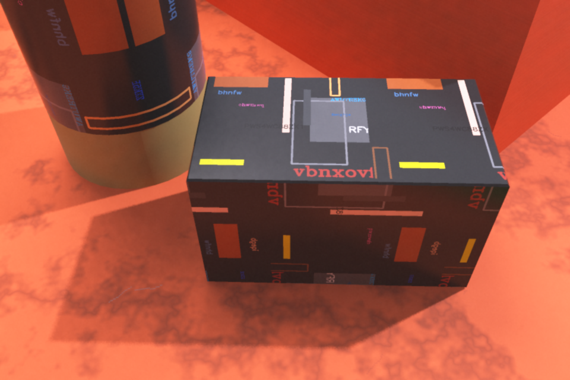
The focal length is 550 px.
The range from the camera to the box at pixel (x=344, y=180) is 21 centimetres.
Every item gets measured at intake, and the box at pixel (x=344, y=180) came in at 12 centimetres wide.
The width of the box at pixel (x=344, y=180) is 12 centimetres.
